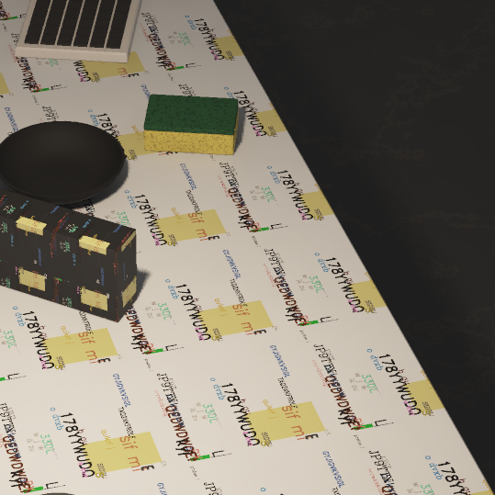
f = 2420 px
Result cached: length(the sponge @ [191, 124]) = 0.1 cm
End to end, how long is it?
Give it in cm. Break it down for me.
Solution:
0.1 cm can't be right, so I'll go by the picture.
Depth ≈ 261.7 cm
Edges: (144, 121), (237, 127)
Apparent size = √((237 − 144)² + (127 − 121)²) = 93 px
Real size = depth × apparent size ÷ focal length = 261.7 × 93 ÷ 2420 = 10.1 cm
